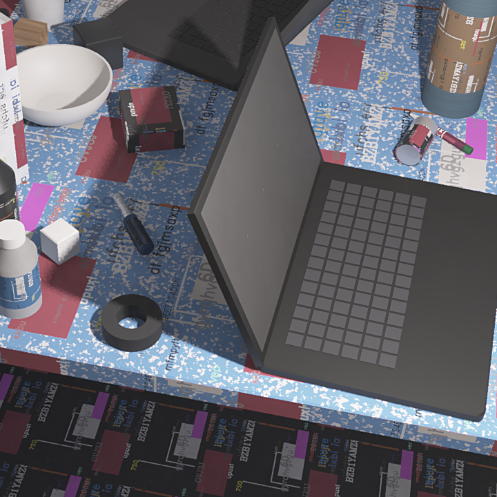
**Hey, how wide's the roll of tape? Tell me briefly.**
Roughly 0.06 m.

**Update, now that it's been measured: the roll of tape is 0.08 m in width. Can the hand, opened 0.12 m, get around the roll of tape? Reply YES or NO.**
YES

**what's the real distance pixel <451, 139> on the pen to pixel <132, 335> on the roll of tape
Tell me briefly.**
I get 0.66 m.

